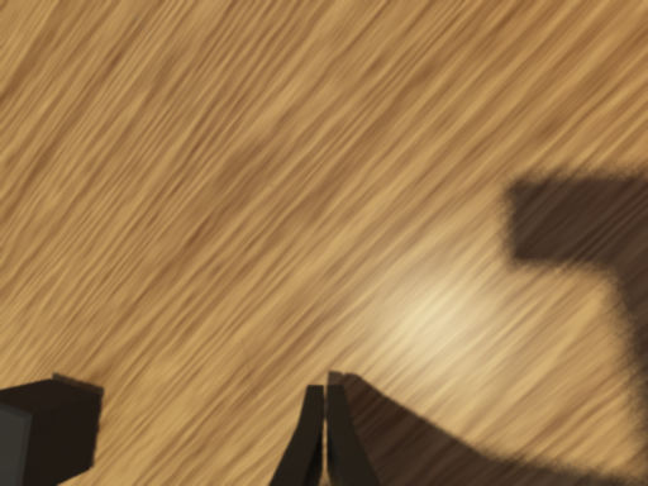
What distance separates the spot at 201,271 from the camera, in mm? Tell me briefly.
It's roughly 171 millimetres from the lens.

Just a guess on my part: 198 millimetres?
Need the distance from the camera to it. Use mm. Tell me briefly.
Close to 171 millimetres.

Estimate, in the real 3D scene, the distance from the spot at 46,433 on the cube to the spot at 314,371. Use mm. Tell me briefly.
Close to 107 millimetres.

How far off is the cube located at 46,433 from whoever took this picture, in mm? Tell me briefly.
I'd estimate 162 millimetres.

